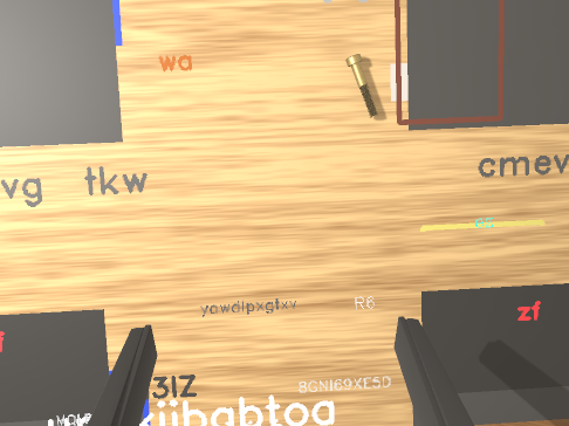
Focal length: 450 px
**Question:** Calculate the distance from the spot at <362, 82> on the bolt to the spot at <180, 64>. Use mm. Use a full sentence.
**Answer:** From the spot at <362, 82> on the bolt to the spot at <180, 64> it is 92mm.

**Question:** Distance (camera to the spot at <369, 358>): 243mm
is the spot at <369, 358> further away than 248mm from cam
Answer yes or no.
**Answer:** no

